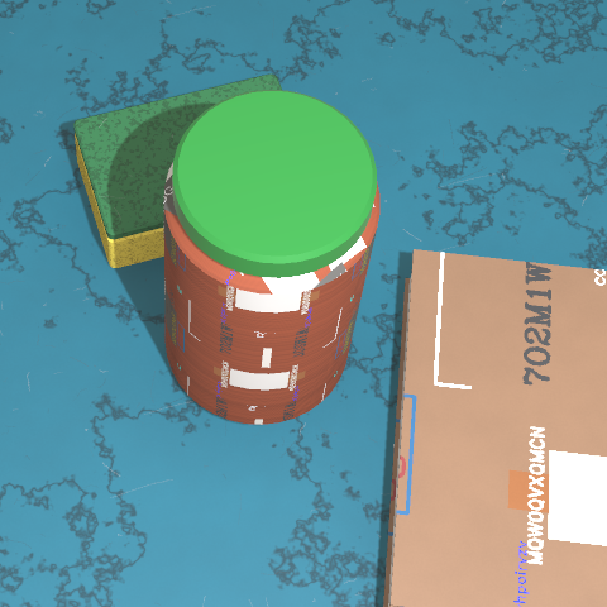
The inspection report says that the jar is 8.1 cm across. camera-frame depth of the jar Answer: 57.1 cm
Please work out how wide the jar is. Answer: 8.1 cm
